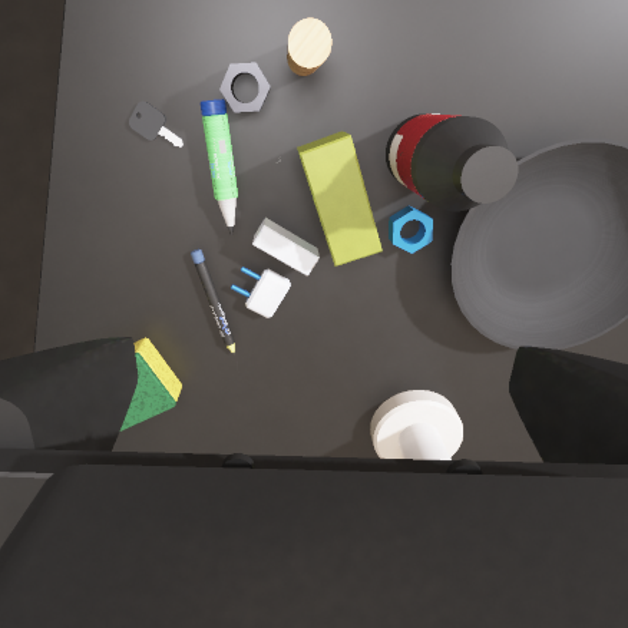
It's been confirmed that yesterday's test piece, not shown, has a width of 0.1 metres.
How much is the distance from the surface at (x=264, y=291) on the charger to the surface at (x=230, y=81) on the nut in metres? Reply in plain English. Close to 0.168 metres.
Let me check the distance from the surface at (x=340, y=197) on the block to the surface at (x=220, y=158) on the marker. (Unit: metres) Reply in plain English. ~0.098 metres
